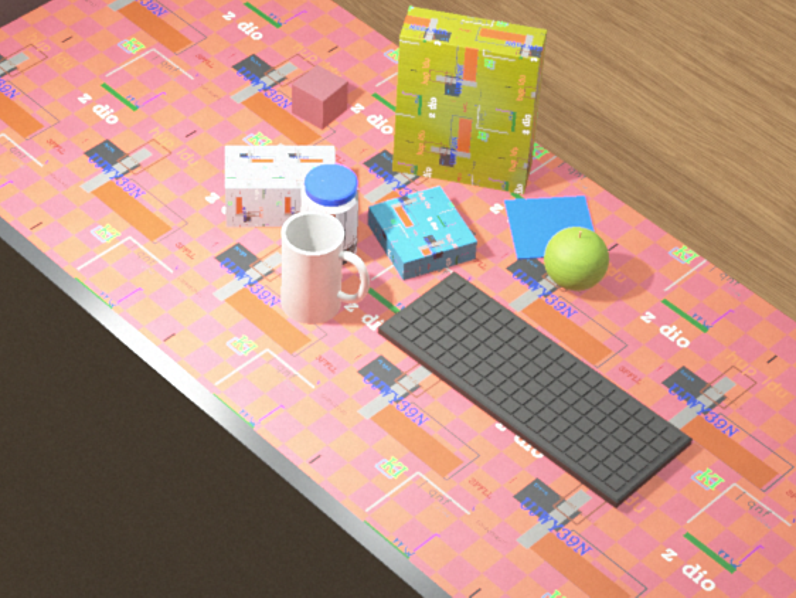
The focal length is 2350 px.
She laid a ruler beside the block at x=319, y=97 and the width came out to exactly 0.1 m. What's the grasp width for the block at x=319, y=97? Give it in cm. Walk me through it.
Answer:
True span = 10.0 cm (as stated)
So the width is 10.0 cm.
